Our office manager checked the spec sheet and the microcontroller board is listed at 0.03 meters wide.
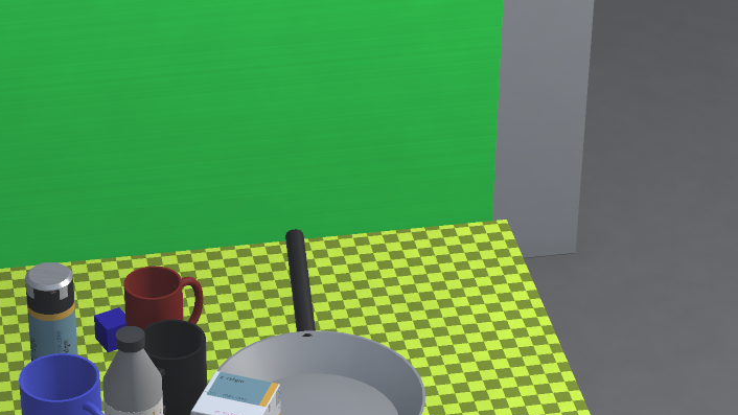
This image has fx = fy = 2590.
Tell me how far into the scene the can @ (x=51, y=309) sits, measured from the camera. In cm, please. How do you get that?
True size ≈ 5.1 cm
Edges: (28, 312), (74, 309)
Apparent size = sqrt((74 - 28)^2 + (312 - 309)^2) = 46 px
Distance from the camera = focal length * true size / apparent size = 2590 * 5.1 / 46 = 287.2 cm
